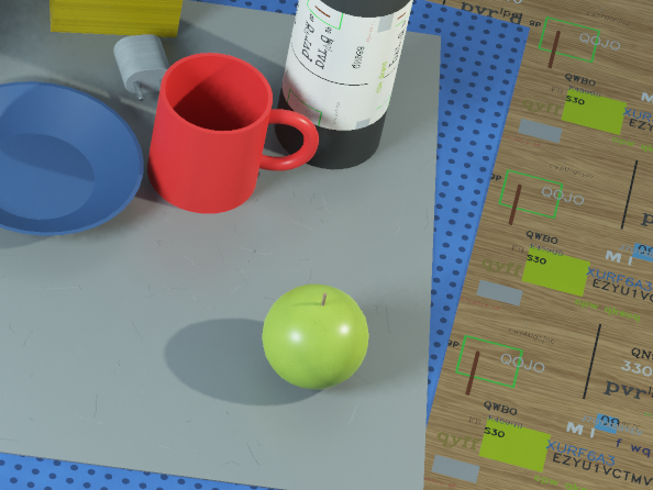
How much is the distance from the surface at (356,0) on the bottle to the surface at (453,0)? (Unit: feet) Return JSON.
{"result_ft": 4.4}

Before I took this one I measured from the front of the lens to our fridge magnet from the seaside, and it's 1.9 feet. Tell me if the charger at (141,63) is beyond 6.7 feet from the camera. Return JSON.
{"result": true}

